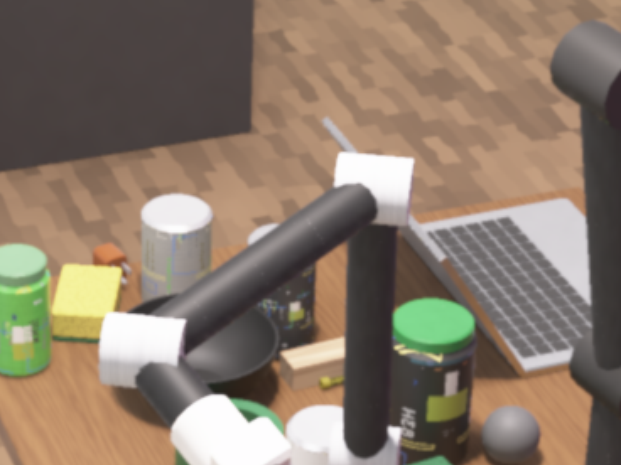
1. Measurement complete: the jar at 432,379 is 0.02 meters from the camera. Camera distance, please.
That 0.02 meters doesn't fit this picture. I'd estimate 2.54 meters.
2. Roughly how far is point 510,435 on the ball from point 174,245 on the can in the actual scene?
0.43 meters
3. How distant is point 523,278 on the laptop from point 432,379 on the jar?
0.38 meters
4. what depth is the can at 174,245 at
2.78 meters
